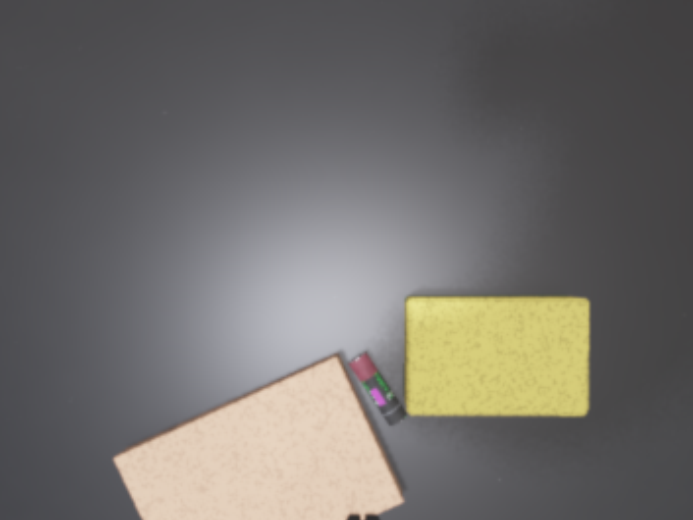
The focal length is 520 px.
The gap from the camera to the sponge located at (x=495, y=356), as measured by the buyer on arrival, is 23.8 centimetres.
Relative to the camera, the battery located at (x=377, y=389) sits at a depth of 25.4 centimetres.
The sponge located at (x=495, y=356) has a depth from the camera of 23.8 centimetres.
